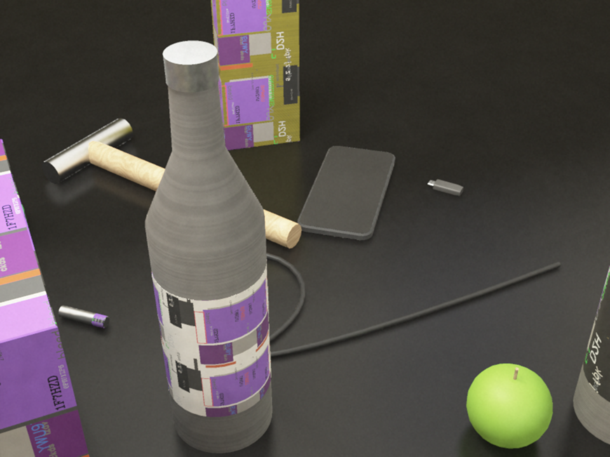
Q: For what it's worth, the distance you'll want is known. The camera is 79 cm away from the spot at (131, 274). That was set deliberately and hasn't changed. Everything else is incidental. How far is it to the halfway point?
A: 39.5 cm.
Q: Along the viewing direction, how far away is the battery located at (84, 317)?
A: 73.1 cm.
